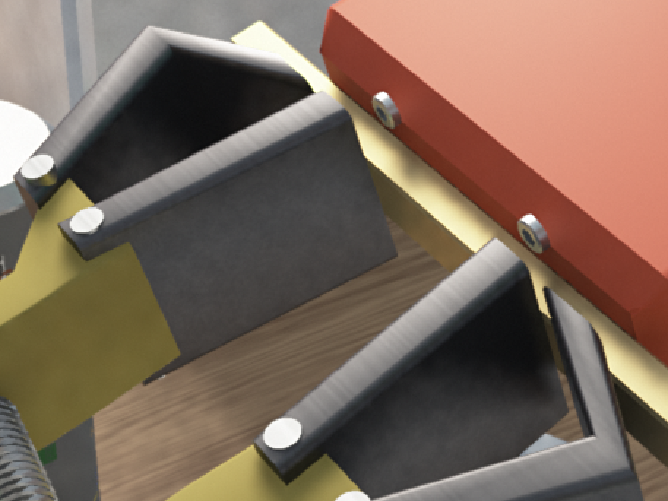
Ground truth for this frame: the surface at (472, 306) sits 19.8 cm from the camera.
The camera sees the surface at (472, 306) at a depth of 19.8 cm.
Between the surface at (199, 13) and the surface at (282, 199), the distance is 30 cm.
